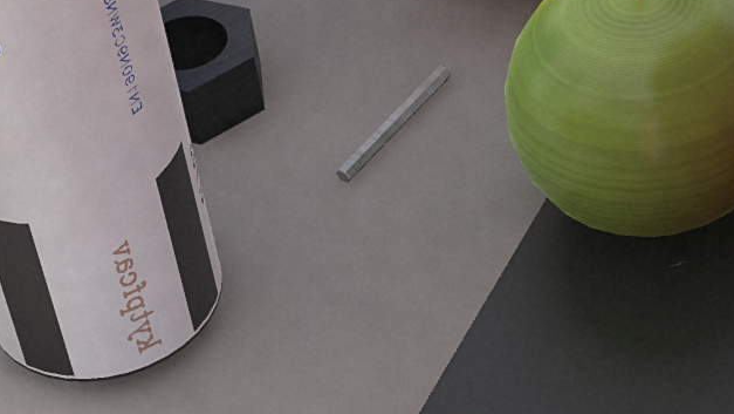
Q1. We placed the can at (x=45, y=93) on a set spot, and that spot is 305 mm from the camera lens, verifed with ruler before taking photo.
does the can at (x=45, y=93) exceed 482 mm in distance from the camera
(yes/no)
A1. No

